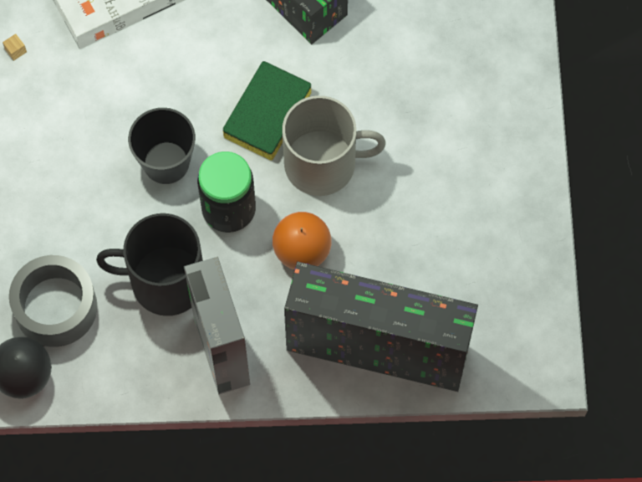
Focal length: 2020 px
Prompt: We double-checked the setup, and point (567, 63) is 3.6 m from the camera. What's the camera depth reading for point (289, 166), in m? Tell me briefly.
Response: 2.5 meters from the camera.

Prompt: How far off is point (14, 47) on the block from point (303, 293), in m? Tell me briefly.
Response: 0.55 meters

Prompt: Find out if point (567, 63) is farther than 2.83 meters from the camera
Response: Yes.

